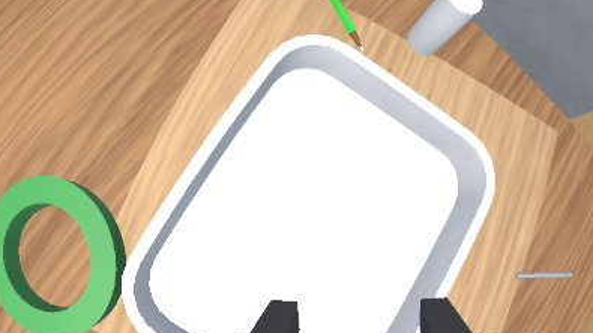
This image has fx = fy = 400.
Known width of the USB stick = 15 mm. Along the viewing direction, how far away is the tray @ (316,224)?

290 mm

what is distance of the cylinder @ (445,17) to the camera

266 mm

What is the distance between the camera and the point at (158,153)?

286 mm

